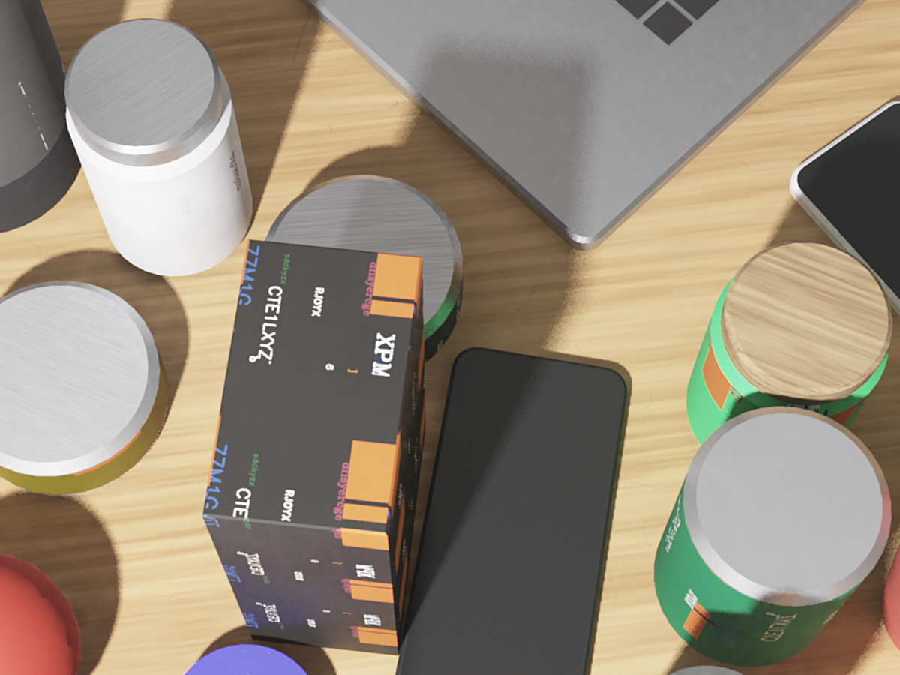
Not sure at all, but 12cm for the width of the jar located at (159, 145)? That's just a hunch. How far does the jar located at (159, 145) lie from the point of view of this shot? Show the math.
Actual size: about 6.3 cm
Edge pixels: (86, 174), (235, 118)
Apparent size = sqrt((235 - 86)^2 + (174 - 118)^2) = 159 px
Focal length: about 1890 px
Distance from the camera = focal length * actual size / apparent size = 1890 * 6.3 / 159 = 74.9 cm
